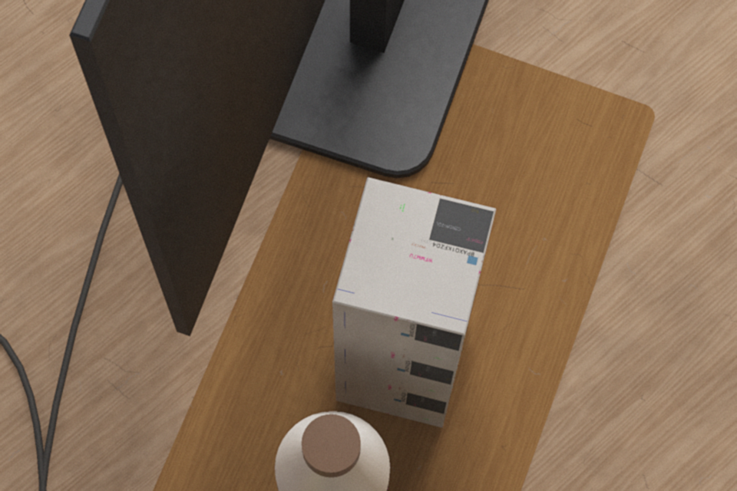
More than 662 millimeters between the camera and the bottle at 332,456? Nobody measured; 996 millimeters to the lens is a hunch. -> Yep.
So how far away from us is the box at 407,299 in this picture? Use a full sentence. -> The depth of the box at 407,299 is 813 millimeters.
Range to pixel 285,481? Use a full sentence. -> Pixel 285,481 sits 841 millimeters from the camera.
